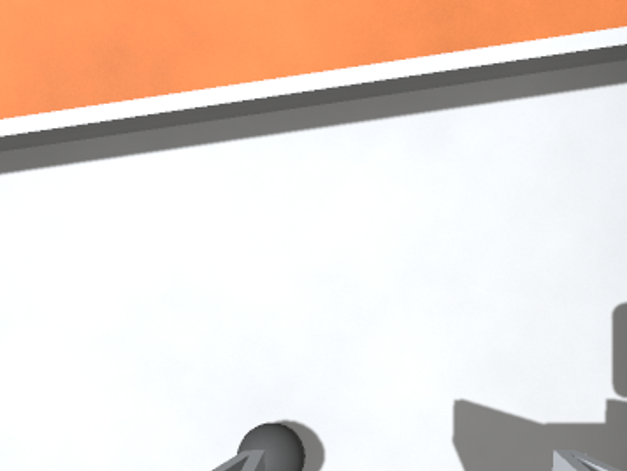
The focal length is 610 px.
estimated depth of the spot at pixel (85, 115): 20.5 cm
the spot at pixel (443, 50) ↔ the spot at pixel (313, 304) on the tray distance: 10.4 cm
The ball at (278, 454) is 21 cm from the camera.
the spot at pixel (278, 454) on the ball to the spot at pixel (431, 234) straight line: 9.6 cm
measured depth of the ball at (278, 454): 21 cm
